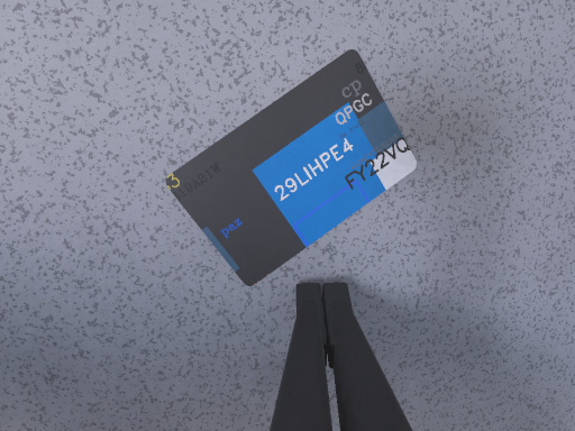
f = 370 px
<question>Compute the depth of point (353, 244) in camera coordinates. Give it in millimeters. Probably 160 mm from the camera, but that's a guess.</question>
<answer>154 mm</answer>
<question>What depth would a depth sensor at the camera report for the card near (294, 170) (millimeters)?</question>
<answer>141 mm</answer>
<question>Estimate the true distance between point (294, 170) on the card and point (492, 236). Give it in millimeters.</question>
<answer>98 mm</answer>
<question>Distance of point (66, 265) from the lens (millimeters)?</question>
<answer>133 mm</answer>
